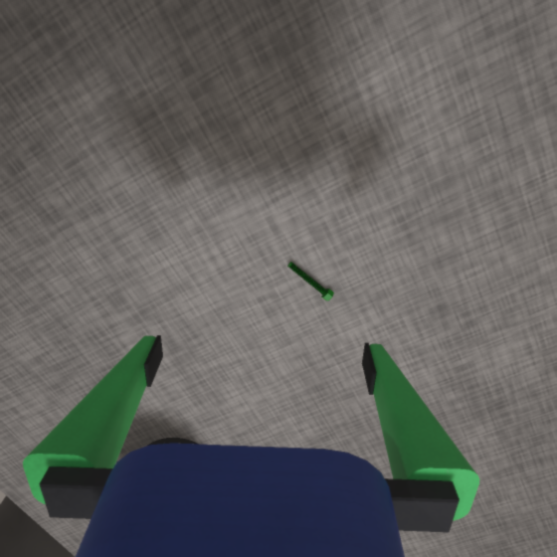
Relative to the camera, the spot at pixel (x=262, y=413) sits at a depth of 0.306 metres.
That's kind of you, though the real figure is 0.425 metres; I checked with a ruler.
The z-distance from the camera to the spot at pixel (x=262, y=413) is 0.425 metres.
